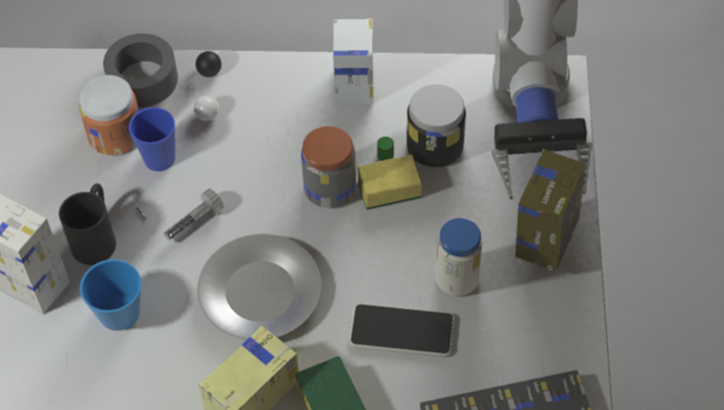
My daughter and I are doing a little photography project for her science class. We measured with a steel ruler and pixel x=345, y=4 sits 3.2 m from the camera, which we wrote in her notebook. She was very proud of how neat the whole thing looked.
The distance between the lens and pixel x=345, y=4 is 3.2 m.
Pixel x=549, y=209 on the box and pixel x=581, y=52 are 1.24 m apart.
